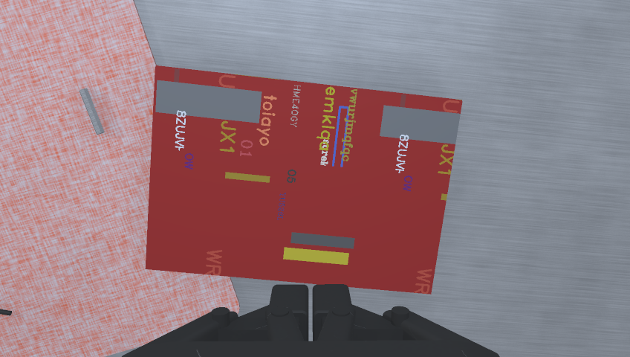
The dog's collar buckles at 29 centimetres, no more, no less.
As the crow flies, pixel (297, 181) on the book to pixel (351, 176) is 4 centimetres.
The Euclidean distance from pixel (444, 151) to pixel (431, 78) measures 7 centimetres.
